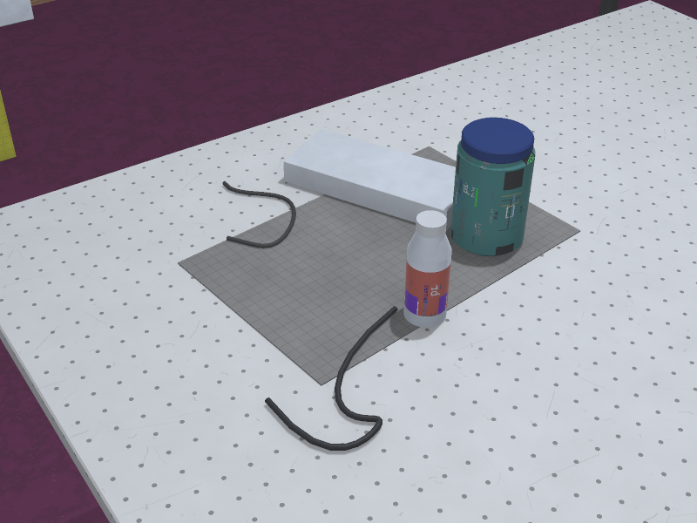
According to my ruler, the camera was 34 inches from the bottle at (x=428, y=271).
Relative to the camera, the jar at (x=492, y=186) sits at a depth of 37 inches.
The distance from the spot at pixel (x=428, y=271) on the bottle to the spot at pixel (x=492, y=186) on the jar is 5 inches.
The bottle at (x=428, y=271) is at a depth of 34 inches.
